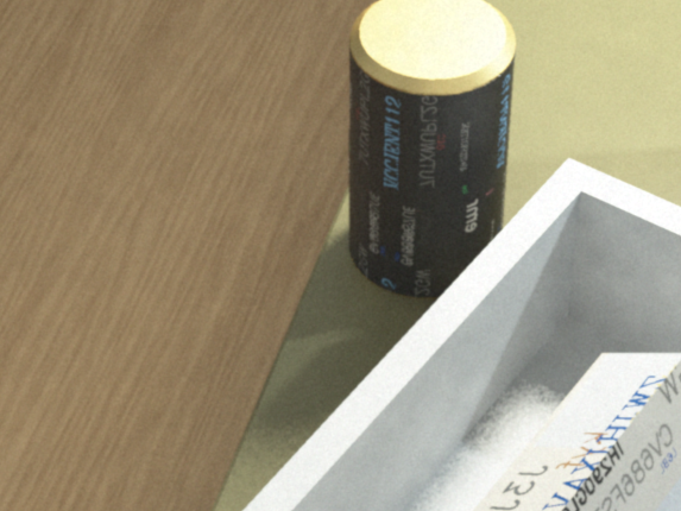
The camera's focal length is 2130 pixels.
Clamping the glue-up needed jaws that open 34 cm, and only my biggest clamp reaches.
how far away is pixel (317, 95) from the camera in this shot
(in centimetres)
Pixel (317, 95) sits about 213.1 cm away.
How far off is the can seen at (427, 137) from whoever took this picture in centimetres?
Its depth is about 83.7 cm.
